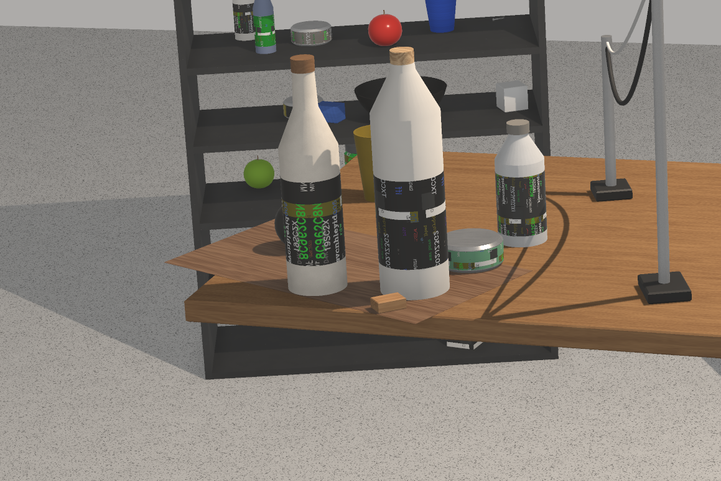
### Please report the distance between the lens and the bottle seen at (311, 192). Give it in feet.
The distance between the lens and the bottle seen at (311, 192) is 11 feet.

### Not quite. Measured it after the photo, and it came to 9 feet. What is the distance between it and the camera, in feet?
The camera is separated from the bottle seen at (311, 192) by 9 feet.

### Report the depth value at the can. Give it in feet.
The can sits 9 feet from the camera.

